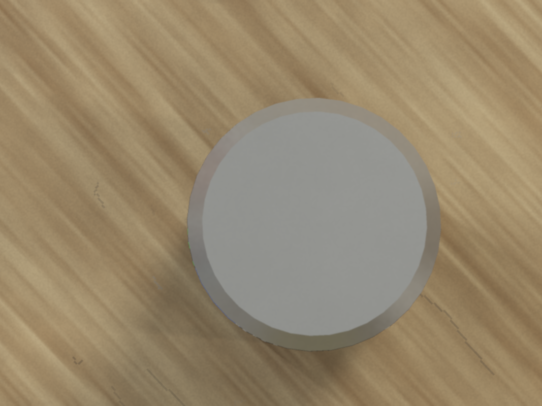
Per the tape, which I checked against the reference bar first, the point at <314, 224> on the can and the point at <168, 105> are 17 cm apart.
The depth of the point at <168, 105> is 78.3 cm.
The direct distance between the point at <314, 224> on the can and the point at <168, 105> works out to 17 cm.
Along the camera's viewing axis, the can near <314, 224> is 62.9 cm out.
